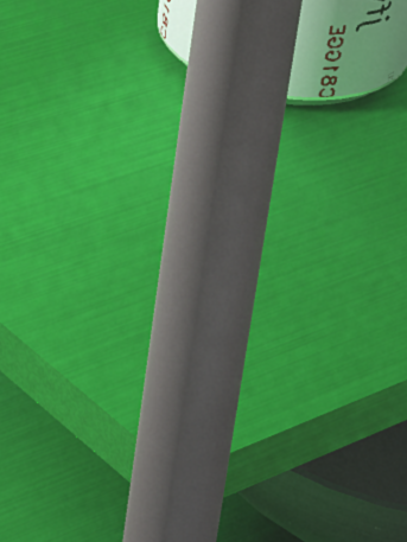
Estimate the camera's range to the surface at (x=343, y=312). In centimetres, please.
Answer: 70.2
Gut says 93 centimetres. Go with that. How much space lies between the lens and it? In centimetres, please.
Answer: 70.2
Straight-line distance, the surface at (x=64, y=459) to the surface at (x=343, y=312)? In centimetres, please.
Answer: 23.6
